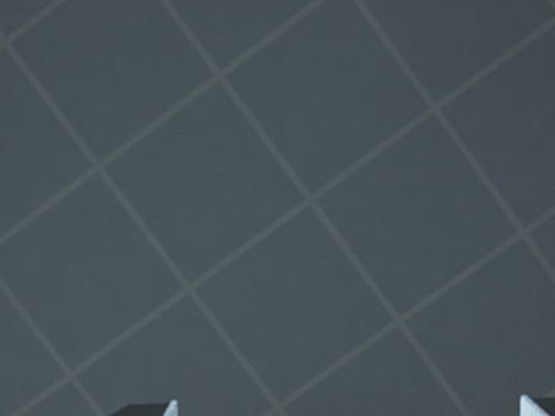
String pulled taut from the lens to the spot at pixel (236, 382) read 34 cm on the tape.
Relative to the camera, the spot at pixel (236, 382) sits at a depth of 34 cm.
